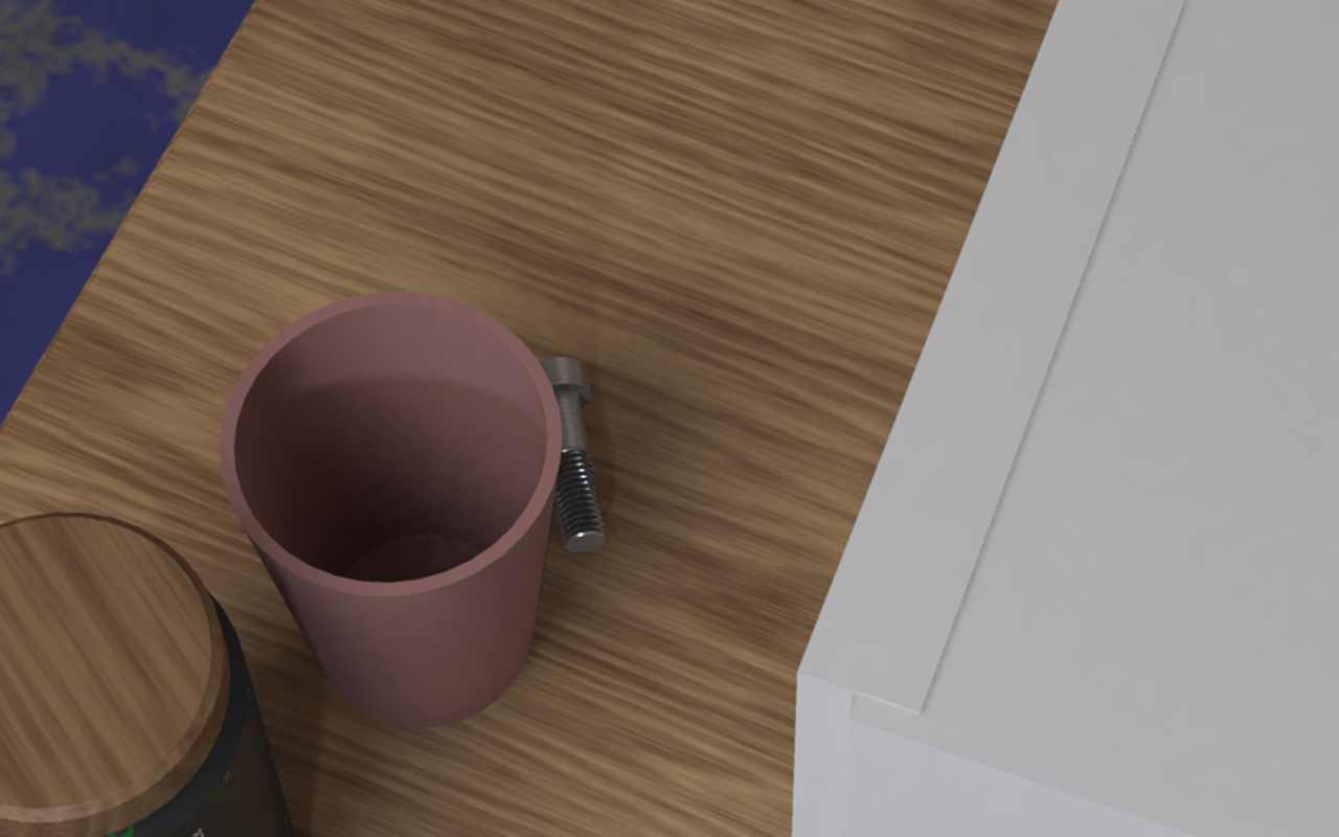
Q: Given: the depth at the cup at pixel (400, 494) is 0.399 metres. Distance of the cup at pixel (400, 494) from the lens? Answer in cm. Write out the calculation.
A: Distance = 39.9 cm (given)
No estimate is needed, so the answer is 39.9 cm.
